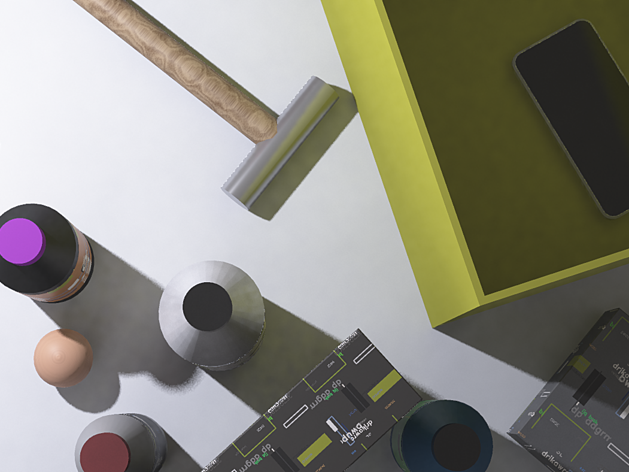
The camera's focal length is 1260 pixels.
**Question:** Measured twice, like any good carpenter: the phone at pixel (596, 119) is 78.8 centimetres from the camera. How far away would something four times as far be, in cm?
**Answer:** 315.2 centimetres

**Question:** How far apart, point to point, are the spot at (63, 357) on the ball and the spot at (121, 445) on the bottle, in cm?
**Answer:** 11.6 centimetres

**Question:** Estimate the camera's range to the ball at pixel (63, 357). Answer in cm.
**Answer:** 73.2 centimetres

